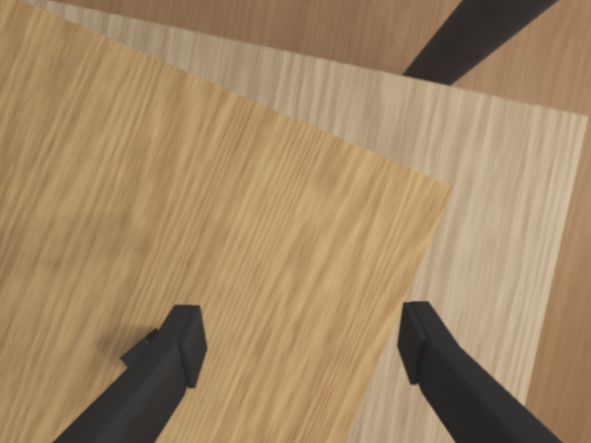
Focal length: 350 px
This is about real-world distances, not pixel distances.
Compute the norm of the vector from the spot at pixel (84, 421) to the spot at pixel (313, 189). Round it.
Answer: about 0.17 m
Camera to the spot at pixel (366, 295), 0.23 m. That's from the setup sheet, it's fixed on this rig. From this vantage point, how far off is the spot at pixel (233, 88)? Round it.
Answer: about 0.23 m
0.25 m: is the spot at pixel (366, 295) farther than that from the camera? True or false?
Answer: false
